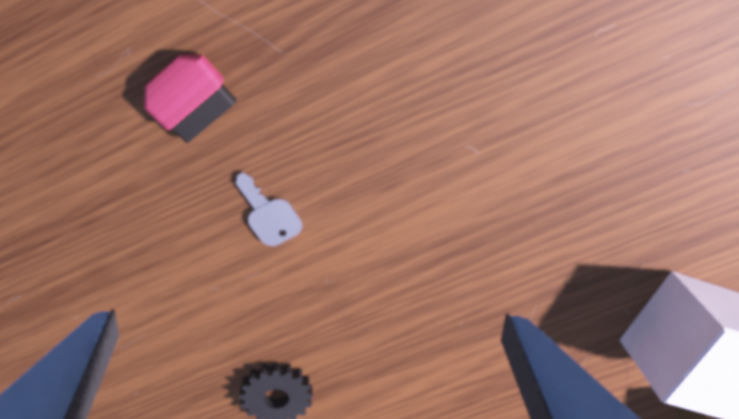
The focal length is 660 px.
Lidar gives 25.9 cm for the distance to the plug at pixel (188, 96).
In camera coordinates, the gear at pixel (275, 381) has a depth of 34 cm.
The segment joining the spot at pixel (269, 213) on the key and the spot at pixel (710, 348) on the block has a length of 20.4 cm.
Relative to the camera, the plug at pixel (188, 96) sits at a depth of 25.9 cm.
